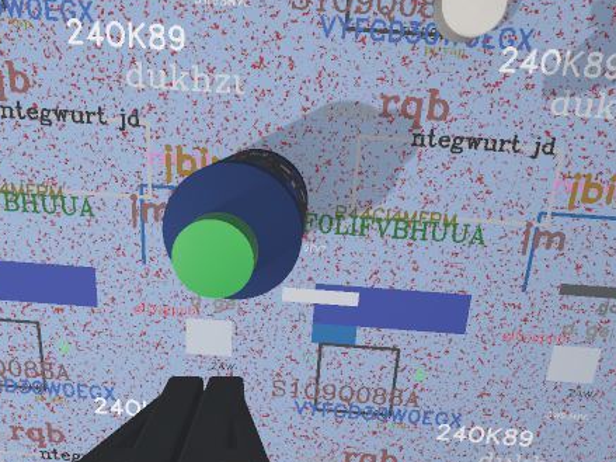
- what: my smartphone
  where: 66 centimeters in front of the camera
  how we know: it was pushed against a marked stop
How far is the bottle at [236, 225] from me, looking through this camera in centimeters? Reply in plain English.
I'd estimate 17 centimeters.
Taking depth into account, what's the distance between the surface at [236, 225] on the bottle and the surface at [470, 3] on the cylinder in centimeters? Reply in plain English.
About 17 centimeters, straight-line.
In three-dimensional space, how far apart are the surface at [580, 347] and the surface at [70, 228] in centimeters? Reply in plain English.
My estimate is 34 centimeters.
